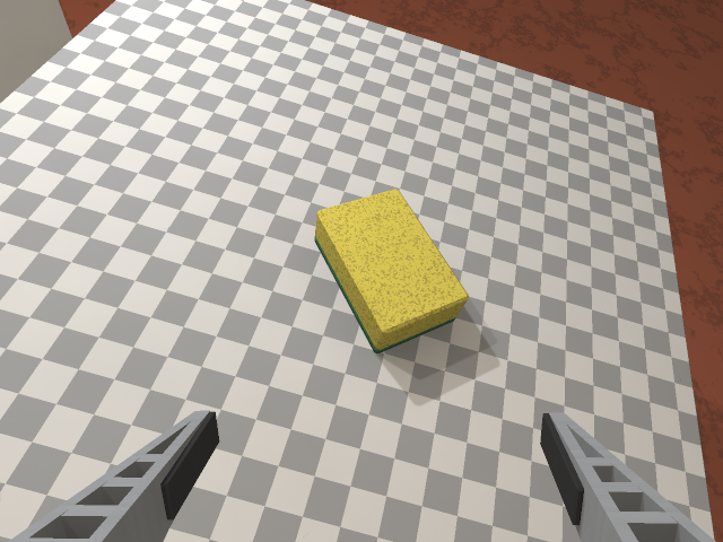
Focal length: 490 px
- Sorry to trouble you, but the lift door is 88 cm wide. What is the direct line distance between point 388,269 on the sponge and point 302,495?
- 15 cm
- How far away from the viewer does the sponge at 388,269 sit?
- 34 cm
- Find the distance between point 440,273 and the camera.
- 34 cm
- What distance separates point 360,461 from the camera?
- 30 cm
